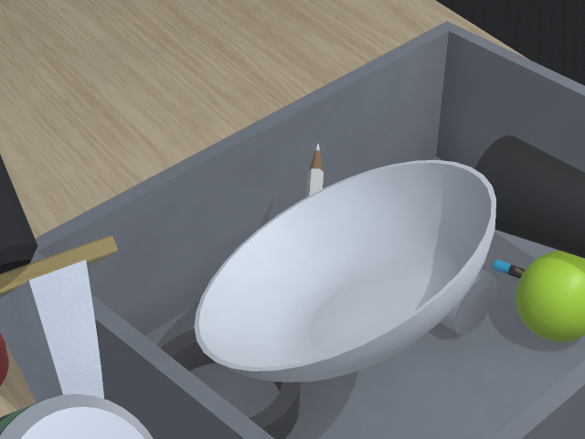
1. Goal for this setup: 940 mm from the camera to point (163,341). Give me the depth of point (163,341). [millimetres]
The camera is 851 mm from point (163,341).
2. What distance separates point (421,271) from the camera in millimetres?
Around 738 mm.
